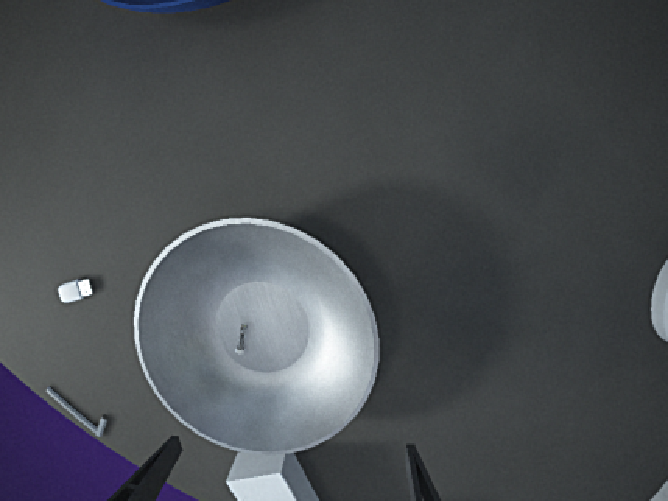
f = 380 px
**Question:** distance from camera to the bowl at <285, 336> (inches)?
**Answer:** roughly 10.1in

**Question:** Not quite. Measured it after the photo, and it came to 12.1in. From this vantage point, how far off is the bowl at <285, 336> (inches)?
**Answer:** 12.1in

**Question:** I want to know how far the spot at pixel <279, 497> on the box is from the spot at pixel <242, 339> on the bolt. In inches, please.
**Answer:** roughly 5.9in

